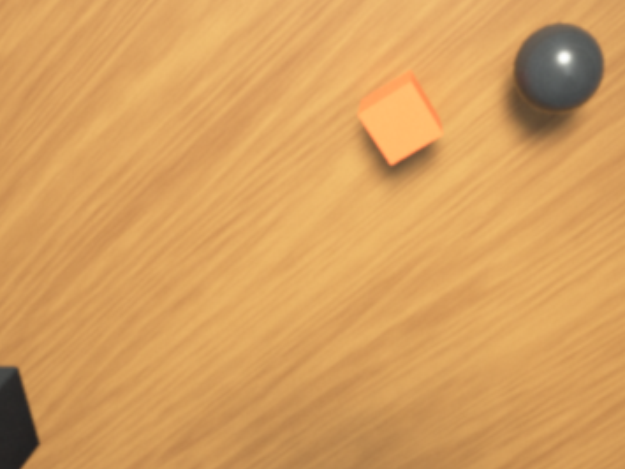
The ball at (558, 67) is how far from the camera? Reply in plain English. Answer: The depth at the ball at (558, 67) is 333 mm.
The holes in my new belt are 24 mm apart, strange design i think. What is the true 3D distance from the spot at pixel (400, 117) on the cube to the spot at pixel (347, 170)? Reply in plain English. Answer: The segment joining the spot at pixel (400, 117) on the cube and the spot at pixel (347, 170) has a length of 76 mm.
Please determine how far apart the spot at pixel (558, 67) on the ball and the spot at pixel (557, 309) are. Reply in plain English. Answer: The straight-line distance between the spot at pixel (558, 67) on the ball and the spot at pixel (557, 309) is 215 mm.
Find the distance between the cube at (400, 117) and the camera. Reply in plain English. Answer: The depth at the cube at (400, 117) is 376 mm.
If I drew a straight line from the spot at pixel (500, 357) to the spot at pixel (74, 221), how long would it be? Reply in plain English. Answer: A straight line from the spot at pixel (500, 357) to the spot at pixel (74, 221) would be 361 mm long.
